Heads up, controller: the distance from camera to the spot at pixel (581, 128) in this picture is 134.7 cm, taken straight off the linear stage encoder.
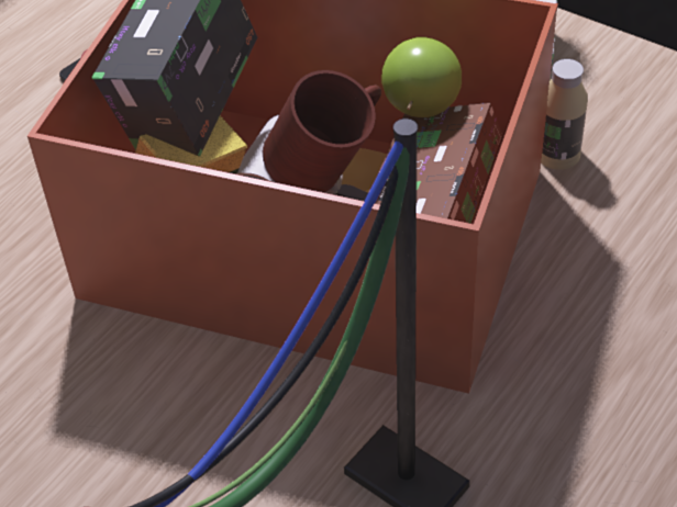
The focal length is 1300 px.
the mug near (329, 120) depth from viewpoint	124.1 cm
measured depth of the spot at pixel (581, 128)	134.7 cm
